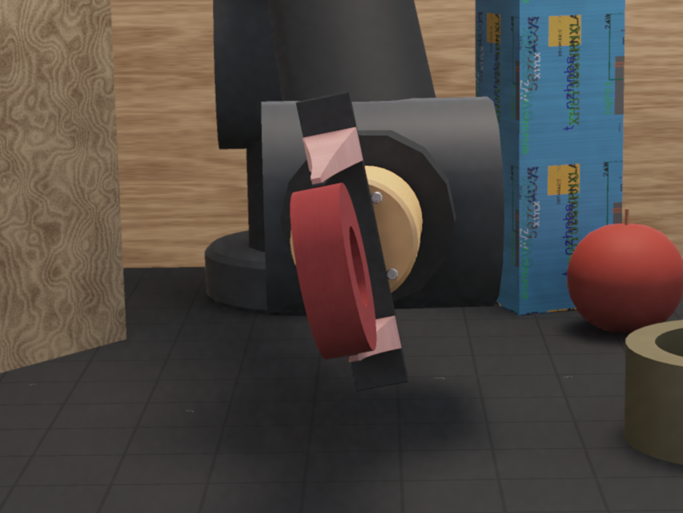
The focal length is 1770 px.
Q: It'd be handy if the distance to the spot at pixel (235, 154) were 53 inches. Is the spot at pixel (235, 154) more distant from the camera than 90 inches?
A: No
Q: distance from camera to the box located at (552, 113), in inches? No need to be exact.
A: Roughly 44 inches
